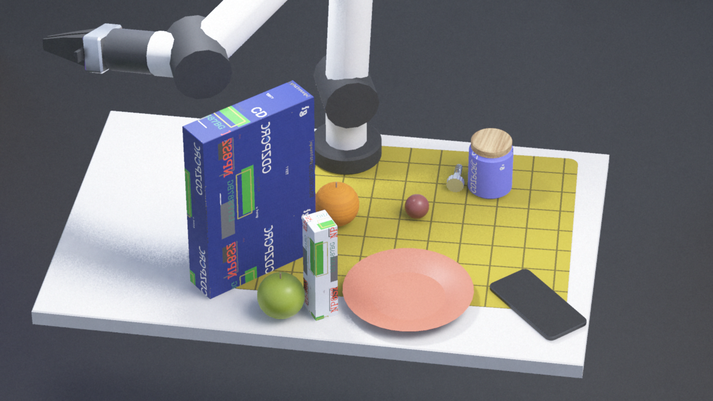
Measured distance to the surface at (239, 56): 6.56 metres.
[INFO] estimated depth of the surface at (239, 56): 6.56 metres.
